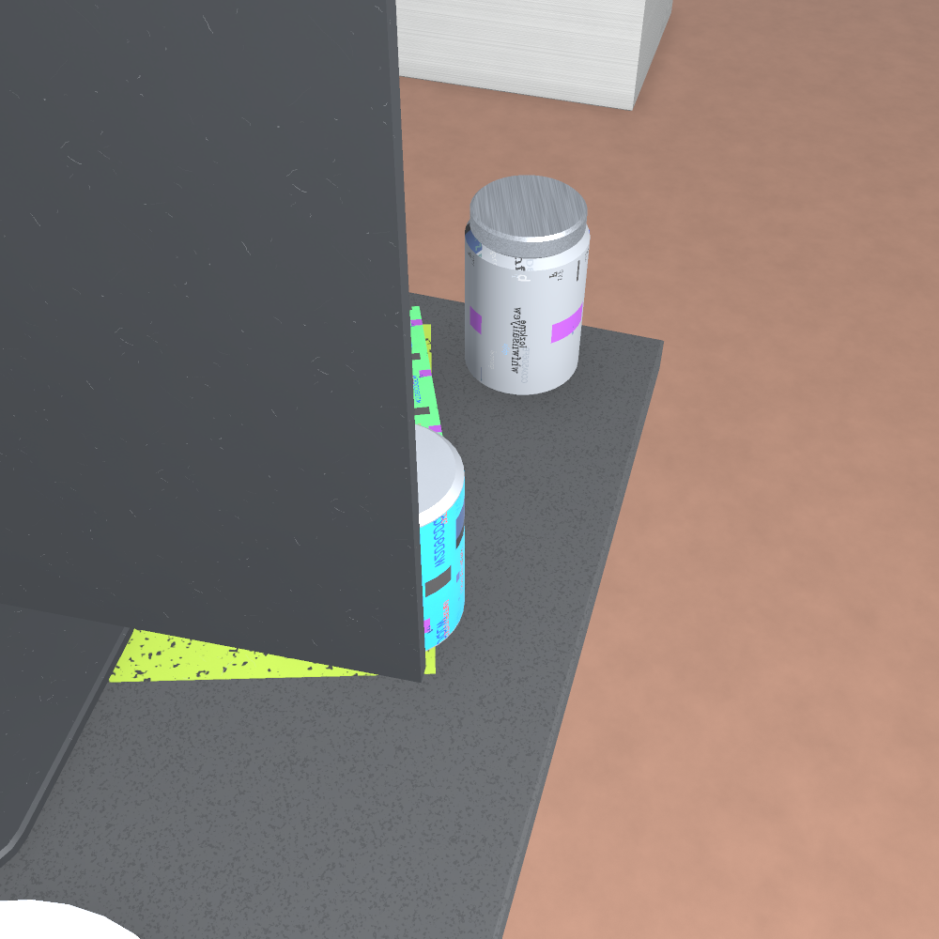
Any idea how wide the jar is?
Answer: 7.4 centimetres.
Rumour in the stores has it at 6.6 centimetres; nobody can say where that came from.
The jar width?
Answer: 7.4 centimetres.
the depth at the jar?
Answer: 65.9 centimetres.
